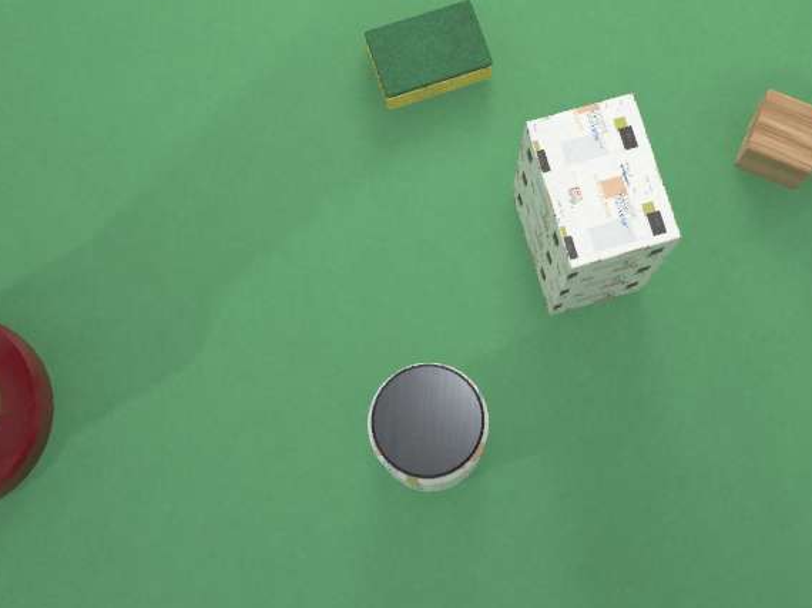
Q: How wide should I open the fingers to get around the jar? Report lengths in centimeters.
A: approx. 7.6 cm
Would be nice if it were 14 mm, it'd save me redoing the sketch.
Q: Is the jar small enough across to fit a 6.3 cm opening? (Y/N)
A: N
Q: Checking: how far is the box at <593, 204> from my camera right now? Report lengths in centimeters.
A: approx. 83.3 cm
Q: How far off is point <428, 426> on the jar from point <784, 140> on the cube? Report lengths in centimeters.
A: approx. 35.4 cm
